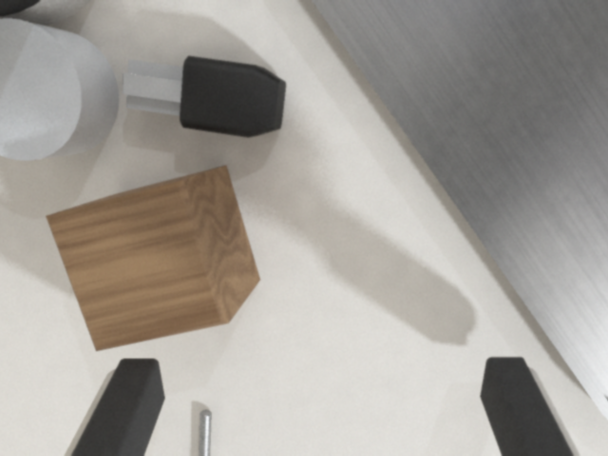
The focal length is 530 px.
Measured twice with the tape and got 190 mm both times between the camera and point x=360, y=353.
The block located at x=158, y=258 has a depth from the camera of 147 mm.
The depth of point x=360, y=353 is 190 mm.
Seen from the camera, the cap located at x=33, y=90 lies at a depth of 162 mm.
